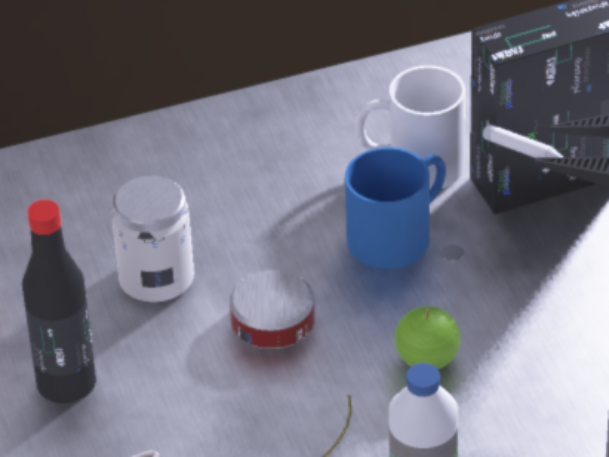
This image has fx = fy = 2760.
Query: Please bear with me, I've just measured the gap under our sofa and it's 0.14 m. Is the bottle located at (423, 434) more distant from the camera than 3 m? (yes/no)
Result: No.
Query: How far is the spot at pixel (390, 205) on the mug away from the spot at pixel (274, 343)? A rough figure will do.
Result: 0.2 m.
